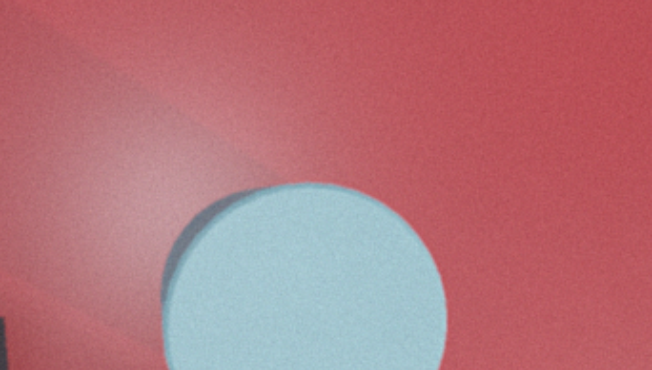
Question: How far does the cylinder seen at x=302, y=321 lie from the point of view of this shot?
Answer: ~139 millimeters.

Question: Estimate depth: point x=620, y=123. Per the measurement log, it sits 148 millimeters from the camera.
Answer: 148 millimeters.

